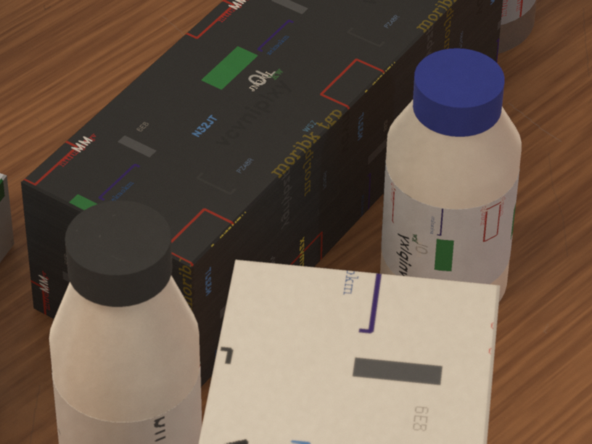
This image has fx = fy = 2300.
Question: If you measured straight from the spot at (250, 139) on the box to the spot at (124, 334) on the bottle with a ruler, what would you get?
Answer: around 14.8 cm

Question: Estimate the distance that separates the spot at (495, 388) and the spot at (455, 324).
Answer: around 24.8 cm

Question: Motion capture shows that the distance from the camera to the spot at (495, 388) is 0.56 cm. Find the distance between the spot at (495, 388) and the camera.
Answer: It looks closer to 79.2 cm, so I'd double-check that 0.56 cm.

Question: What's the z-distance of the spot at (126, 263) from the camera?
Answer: around 64.4 cm

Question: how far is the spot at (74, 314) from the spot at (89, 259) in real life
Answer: around 2.3 cm

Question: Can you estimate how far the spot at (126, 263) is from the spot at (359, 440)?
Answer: around 14.2 cm

